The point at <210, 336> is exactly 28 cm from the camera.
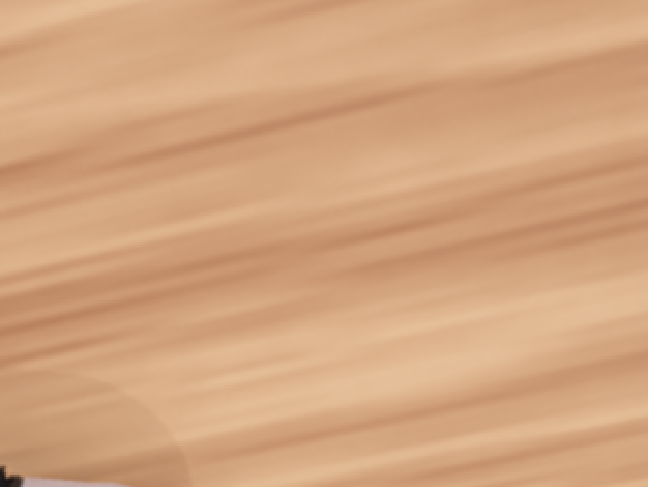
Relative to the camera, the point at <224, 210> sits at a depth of 26.8 cm.
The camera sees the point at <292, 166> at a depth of 26.3 cm.
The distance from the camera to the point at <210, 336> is 28 cm.
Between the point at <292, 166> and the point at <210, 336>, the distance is 4.4 cm.
